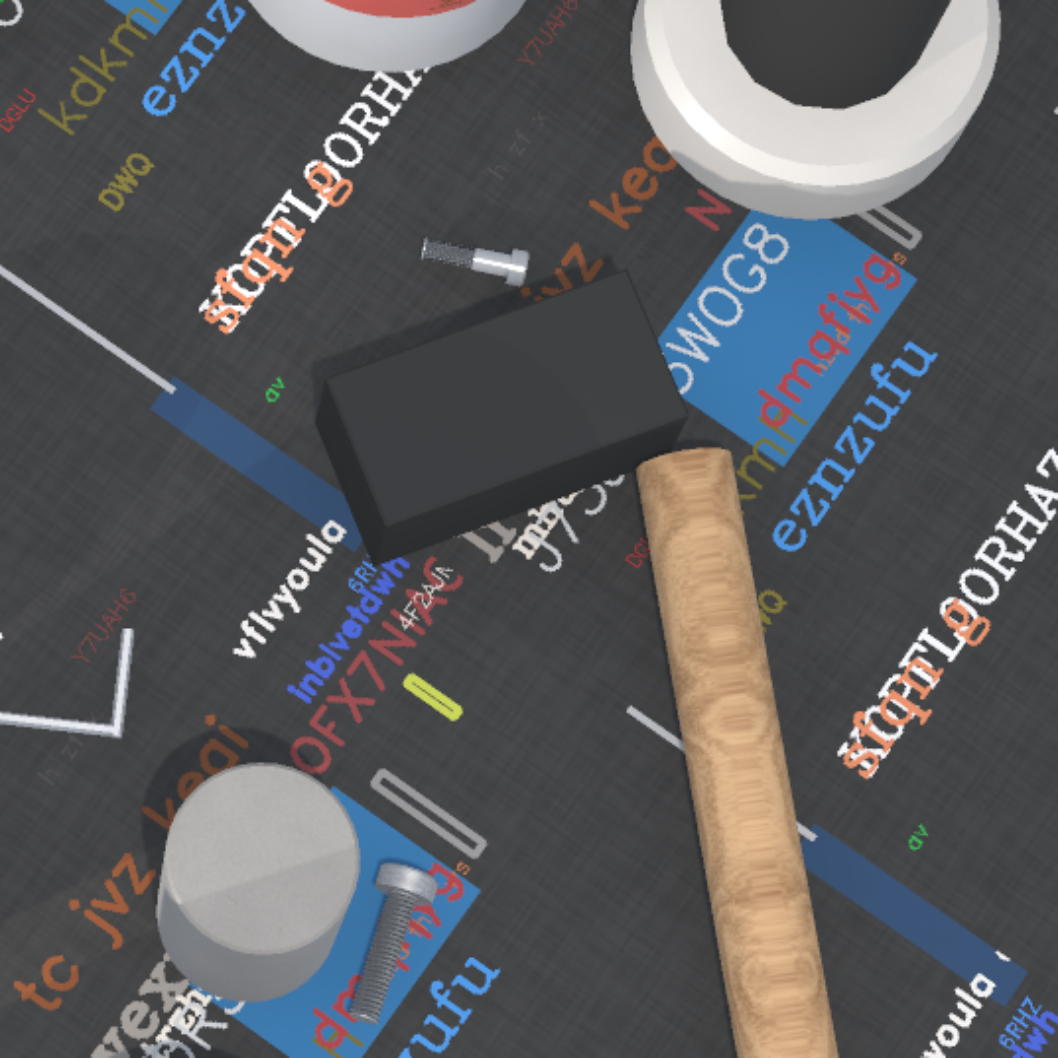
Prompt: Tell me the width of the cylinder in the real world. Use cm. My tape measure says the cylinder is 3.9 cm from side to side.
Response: 3.9 cm

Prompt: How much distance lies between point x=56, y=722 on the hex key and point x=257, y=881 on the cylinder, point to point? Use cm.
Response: ~9 cm

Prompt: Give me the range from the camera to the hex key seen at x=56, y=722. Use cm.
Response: ~98.1 cm

